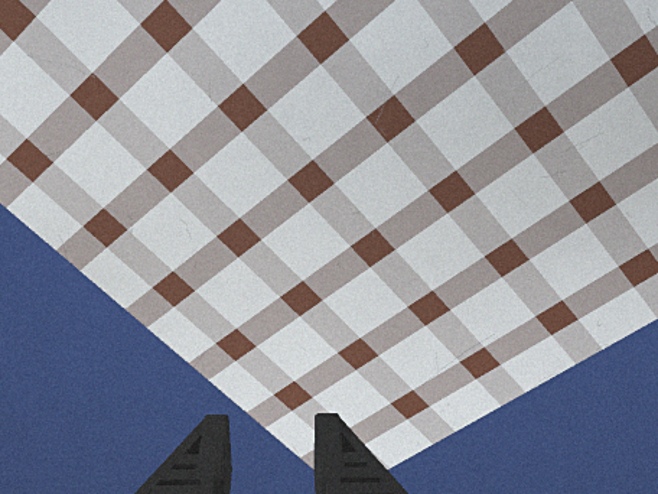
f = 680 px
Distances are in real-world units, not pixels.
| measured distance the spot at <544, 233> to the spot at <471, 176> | 0.04 metres. |
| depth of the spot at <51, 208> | 0.26 metres. |
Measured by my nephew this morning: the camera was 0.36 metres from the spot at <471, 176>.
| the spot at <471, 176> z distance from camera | 0.36 metres. |
